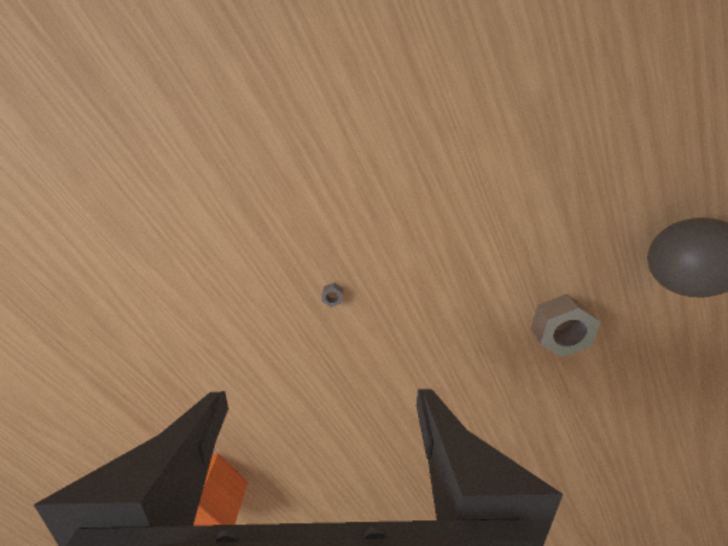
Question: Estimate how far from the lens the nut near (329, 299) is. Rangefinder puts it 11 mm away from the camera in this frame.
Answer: About 240 mm, going by the photo. Is 11 mm a typo?

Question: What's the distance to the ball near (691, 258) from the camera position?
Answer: ~187 mm.

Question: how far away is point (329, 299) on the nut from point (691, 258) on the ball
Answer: ~195 mm.

